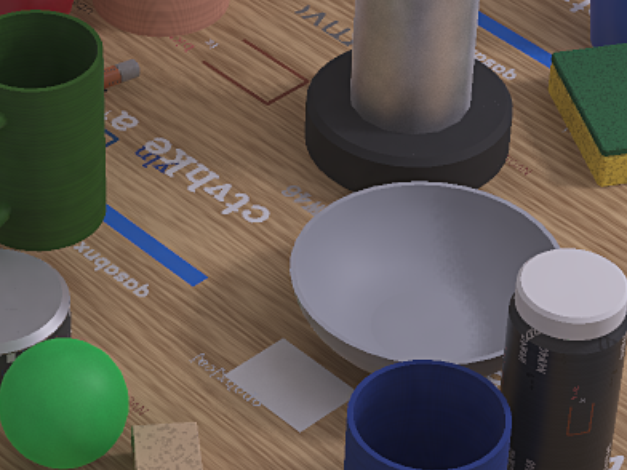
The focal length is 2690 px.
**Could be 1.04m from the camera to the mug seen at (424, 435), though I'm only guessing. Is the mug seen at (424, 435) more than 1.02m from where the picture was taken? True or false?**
true

